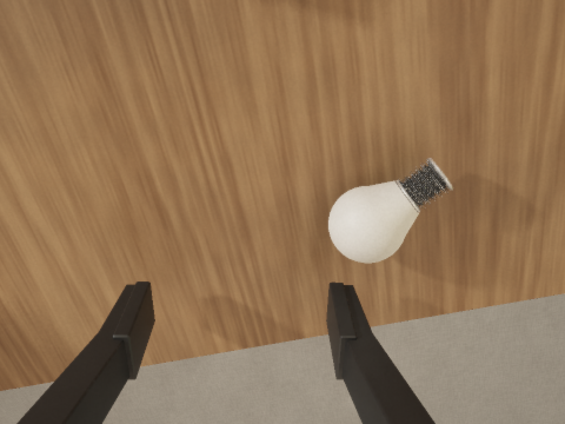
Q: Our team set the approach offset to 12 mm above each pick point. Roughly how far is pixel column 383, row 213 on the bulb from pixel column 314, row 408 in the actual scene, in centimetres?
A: 107.3
